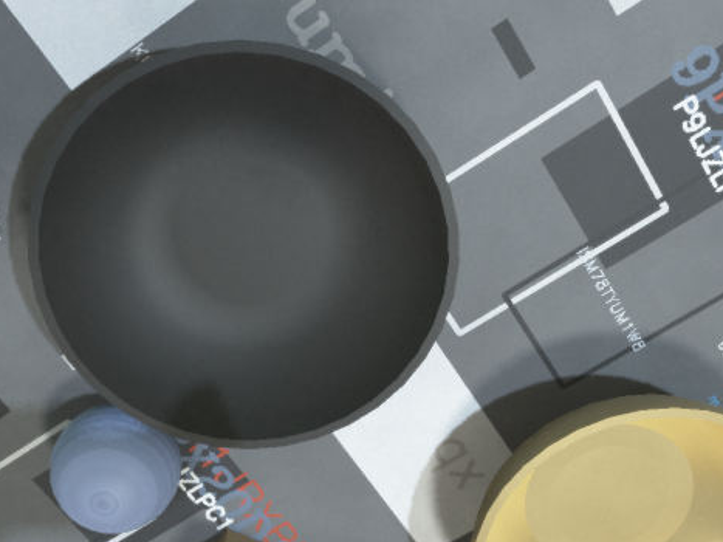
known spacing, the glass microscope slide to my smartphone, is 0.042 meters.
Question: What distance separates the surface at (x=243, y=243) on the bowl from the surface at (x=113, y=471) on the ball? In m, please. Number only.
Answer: 0.079

